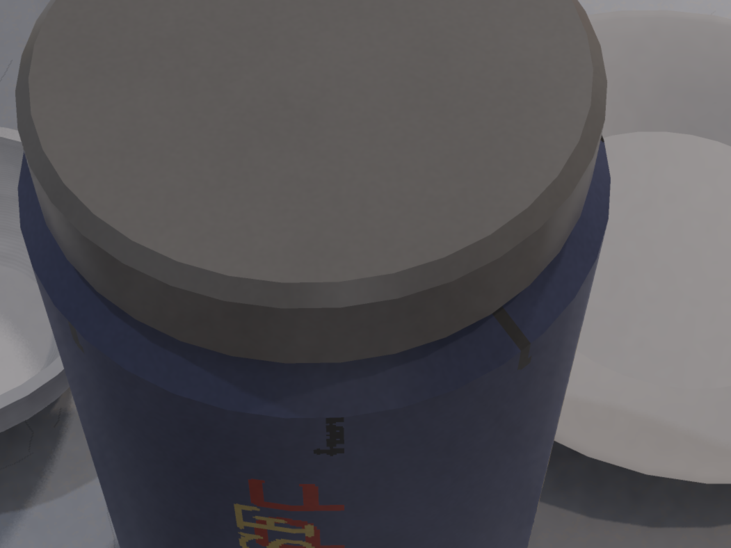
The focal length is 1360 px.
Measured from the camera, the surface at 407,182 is 0.155 m away.
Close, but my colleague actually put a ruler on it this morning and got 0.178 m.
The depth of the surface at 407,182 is 0.178 m.
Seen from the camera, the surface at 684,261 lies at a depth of 0.375 m.
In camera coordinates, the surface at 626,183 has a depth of 0.392 m.
